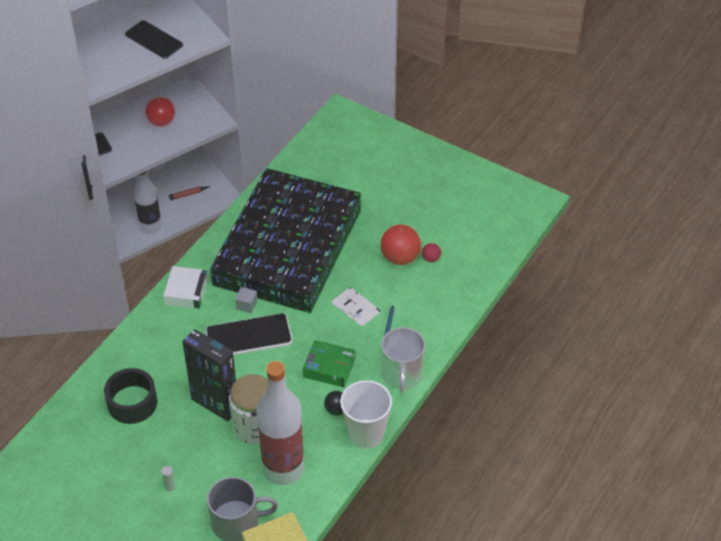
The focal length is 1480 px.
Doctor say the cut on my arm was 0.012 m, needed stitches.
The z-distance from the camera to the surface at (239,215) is 3 m.
